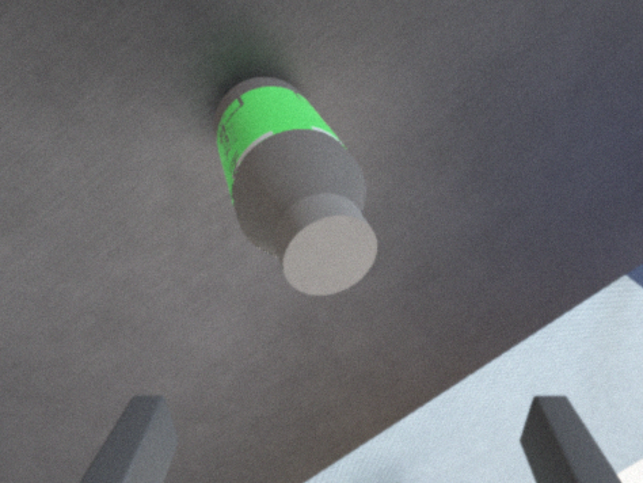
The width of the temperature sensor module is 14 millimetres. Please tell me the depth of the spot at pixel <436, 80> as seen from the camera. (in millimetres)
226 millimetres.

